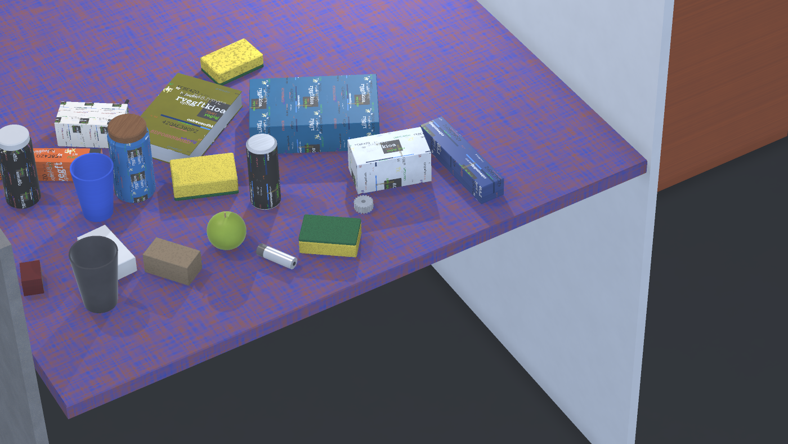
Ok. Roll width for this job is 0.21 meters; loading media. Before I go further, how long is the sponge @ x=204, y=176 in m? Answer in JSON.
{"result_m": 0.11}
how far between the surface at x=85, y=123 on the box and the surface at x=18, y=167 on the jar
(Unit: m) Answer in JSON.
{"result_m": 0.2}
